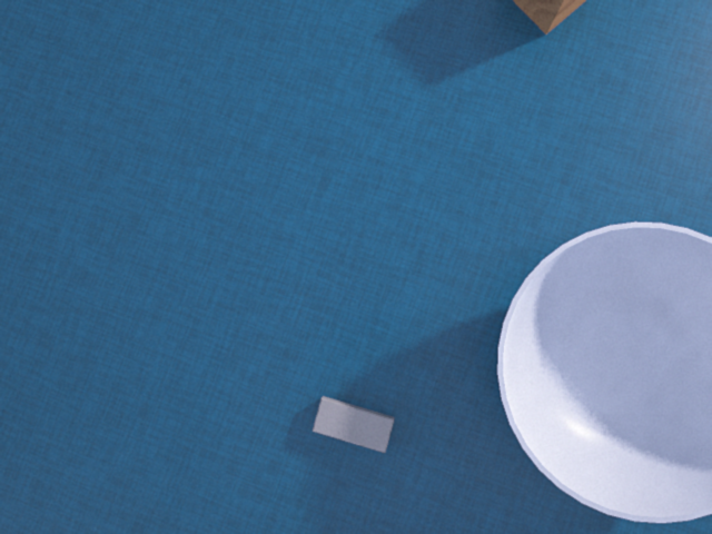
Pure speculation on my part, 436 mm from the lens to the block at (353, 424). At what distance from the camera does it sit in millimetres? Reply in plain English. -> The camera sees the block at (353, 424) at a depth of 383 mm.
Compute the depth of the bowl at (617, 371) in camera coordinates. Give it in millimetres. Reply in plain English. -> Measured from the camera, the bowl at (617, 371) is 382 mm away.
